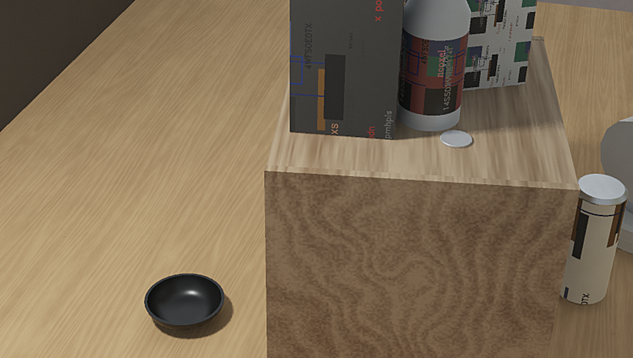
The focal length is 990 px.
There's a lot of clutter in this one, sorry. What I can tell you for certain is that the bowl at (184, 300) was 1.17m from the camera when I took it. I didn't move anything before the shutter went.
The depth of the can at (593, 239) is 1.12m.
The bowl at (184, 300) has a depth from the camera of 1.17m.
